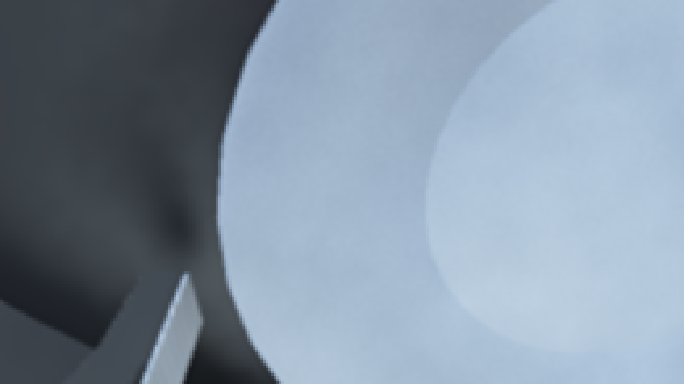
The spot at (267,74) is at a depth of 9.8 cm.
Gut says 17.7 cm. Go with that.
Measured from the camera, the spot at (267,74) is 9.8 cm away.
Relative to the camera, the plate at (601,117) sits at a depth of 11.7 cm.
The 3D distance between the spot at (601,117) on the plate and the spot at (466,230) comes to 3.3 cm.
